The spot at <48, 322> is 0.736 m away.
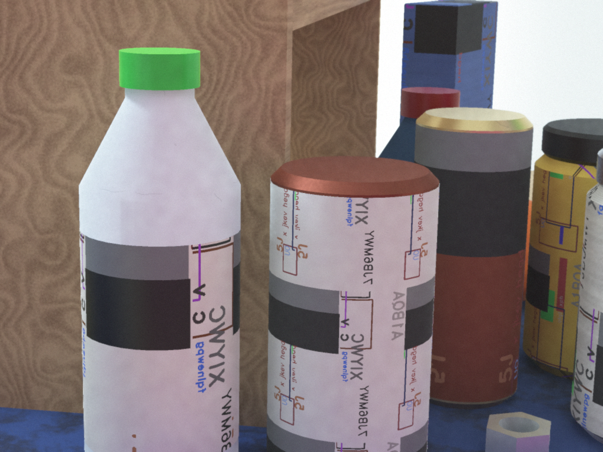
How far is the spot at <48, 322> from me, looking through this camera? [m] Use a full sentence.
The camera is separated from the spot at <48, 322> by 0.736 m.
